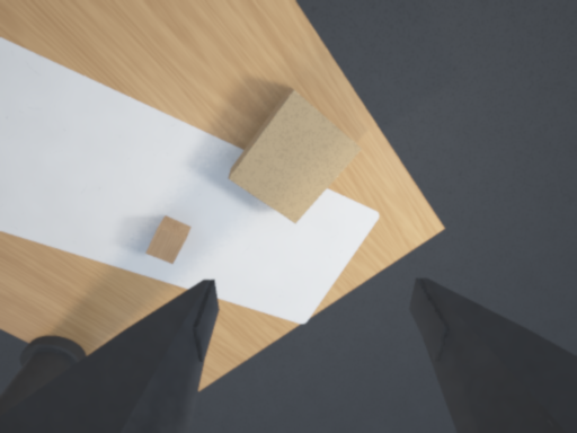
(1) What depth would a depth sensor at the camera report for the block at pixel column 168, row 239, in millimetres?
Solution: 385
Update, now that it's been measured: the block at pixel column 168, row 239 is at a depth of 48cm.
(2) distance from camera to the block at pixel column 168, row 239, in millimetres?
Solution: 480
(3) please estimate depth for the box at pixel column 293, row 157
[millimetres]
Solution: 428
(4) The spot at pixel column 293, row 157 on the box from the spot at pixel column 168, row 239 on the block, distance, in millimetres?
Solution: 238
